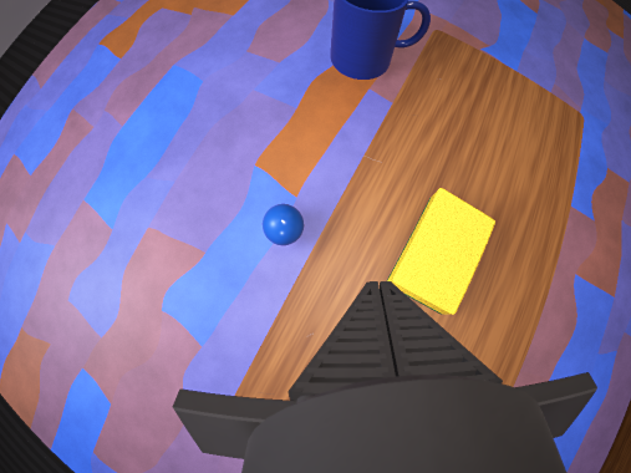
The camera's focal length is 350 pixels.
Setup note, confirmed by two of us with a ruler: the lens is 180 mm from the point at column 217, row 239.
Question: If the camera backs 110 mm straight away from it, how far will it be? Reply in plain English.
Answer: That would be 290 mm.

